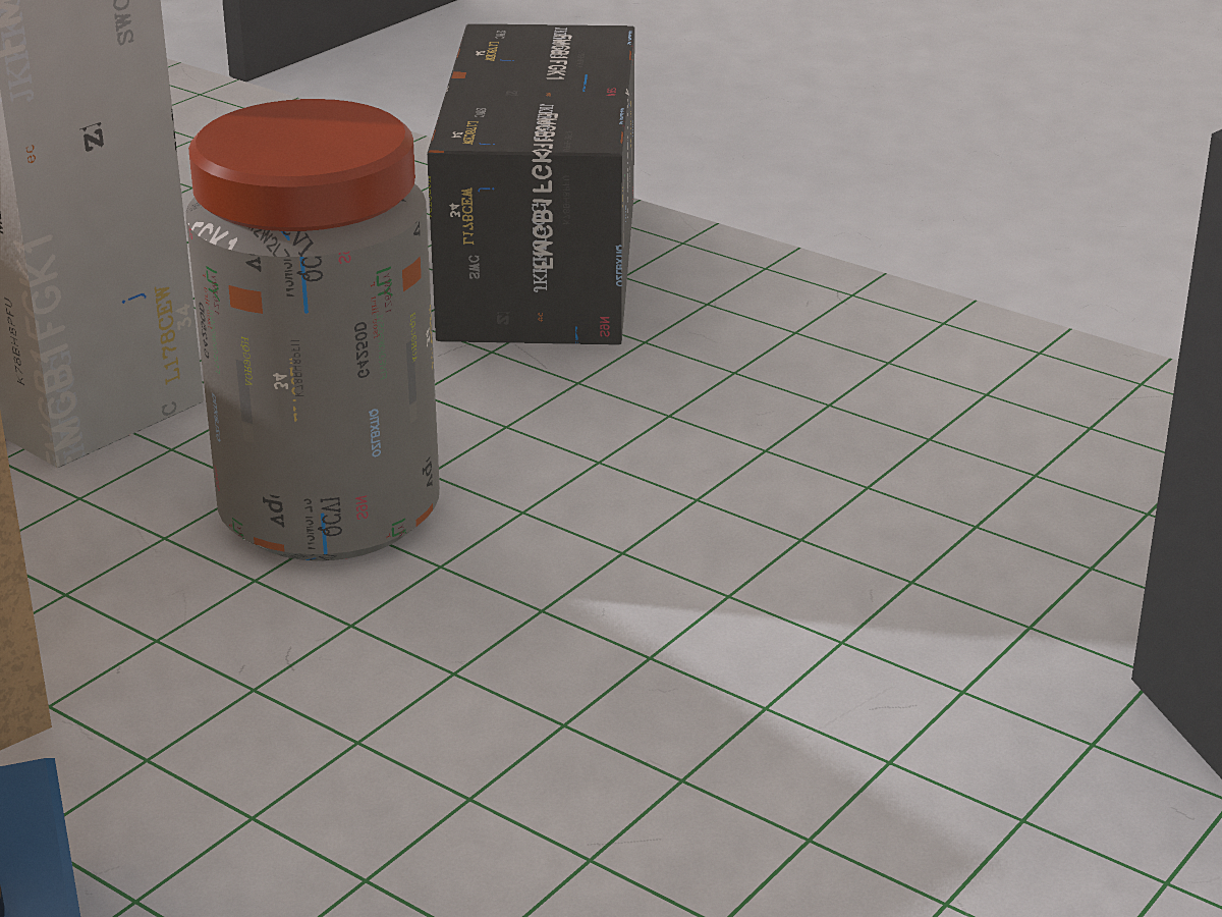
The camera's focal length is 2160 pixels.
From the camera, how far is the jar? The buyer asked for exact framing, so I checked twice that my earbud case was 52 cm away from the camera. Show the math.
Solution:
True span ~ 6.2 cm
Opposite edges: (198, 335), (431, 324)
Span in the image = sqrt((431 - 198)**2 + (335 - 324)**2) = 233 px
Depth = focal length * true span / span in the image = 2160 * 6.2 / 233 = 57.5 cm
